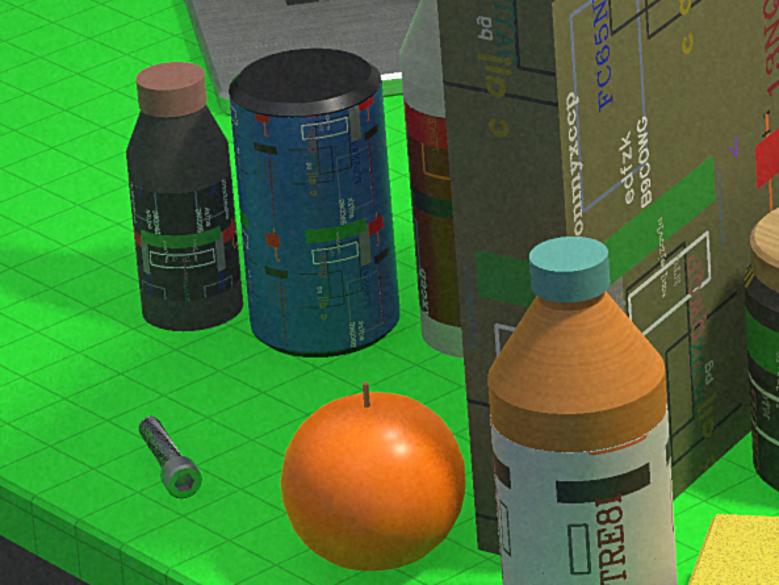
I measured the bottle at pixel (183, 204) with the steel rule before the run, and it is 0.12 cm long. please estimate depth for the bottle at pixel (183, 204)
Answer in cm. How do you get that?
0.12 cm can't be right, so I'll go by the picture.
Actual span ~ 12.0 cm
Edges: (168, 62), (195, 330)
Span in the image = sqrt((195 - 168)**2 + (330 - 62)**2) = 269 px
Focal length ~ 5190 px
Depth = focal length * actual span / span in the image = 5190 * 12.0 / 269 = 231.5 cm
